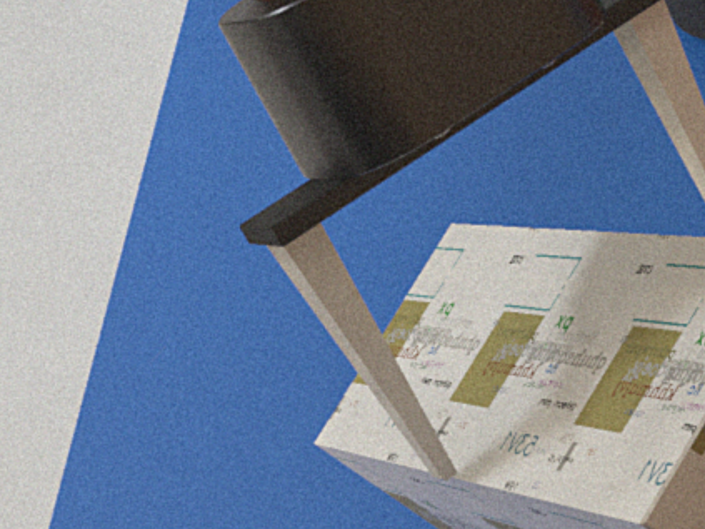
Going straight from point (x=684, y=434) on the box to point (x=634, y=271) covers 83 millimeters.
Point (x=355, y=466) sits 837 millimeters from the camera.
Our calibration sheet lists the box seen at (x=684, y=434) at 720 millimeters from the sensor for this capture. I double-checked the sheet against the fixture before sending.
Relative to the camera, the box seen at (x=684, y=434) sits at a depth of 720 millimeters.
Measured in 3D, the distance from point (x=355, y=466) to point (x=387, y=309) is 464 millimeters.
